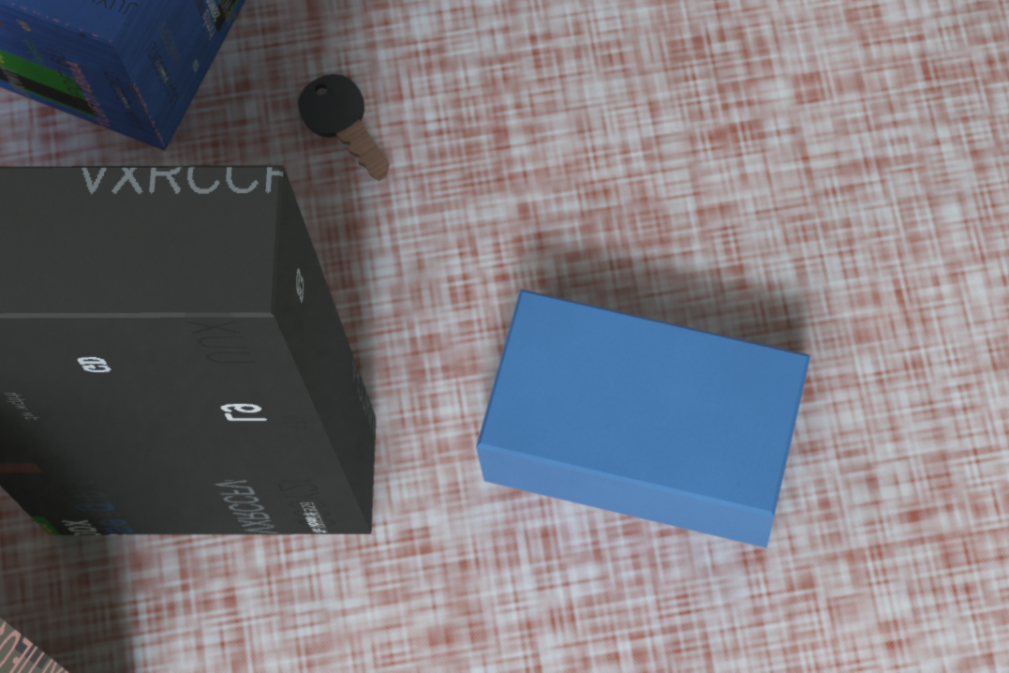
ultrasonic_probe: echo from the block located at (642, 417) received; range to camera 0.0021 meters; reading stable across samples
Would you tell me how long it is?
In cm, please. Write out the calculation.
0.0021 meters can't be right, so I'll go by the picture.
Distance ≈ 61.3 cm
Edge pixels: (494, 384), (788, 451)
Size in pixels = √((788 - 494)² + (451 - 384)²) = 302 px
Focal length ≈ 2160 px
Physical size = distance × size in pixels / focal length = 61.3 × 302 / 2160 = 8.6 cm
